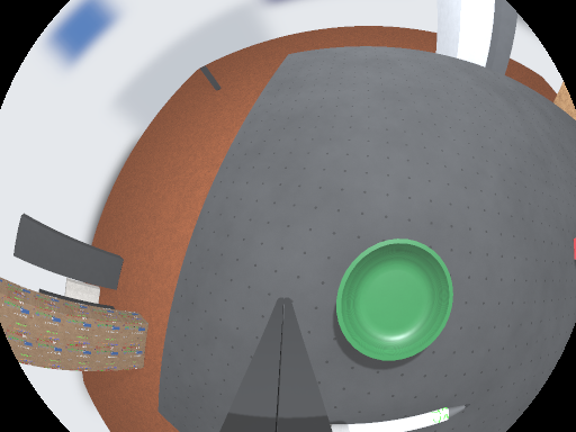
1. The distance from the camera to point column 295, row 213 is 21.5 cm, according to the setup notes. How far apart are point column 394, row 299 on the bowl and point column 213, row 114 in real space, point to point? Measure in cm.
344.9 centimetres
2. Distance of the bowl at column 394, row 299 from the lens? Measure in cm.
14.2 centimetres
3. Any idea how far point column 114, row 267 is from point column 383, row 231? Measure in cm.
346.7 centimetres
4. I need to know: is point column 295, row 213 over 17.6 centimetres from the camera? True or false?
True
